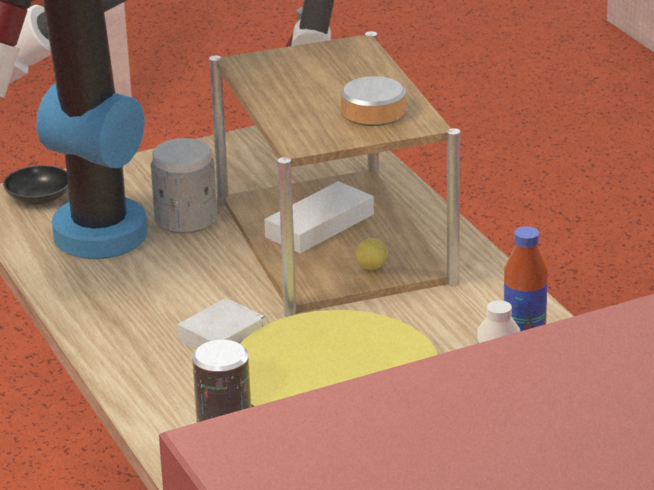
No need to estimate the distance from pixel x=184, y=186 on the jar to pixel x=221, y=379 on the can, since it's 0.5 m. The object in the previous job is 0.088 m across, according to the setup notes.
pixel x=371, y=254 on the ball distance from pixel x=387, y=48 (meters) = 2.1
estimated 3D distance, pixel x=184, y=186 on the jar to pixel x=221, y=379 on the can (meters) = 0.5
